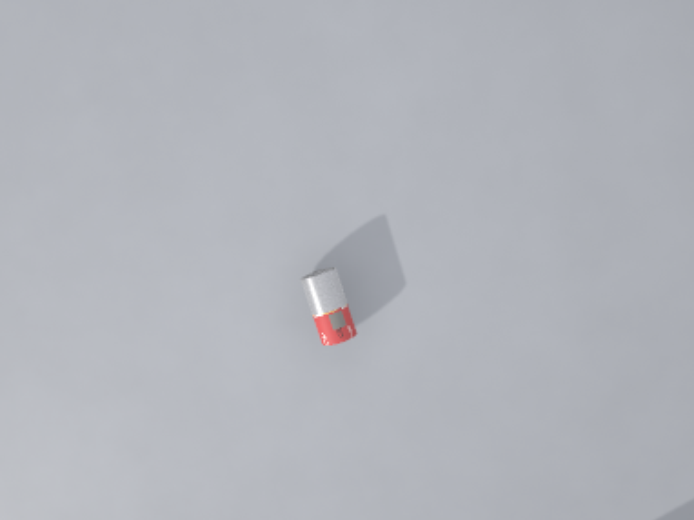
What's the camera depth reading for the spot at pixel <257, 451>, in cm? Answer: 40.9
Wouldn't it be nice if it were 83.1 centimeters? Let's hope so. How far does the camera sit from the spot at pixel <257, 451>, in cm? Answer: 40.9
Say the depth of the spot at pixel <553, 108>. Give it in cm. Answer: 39
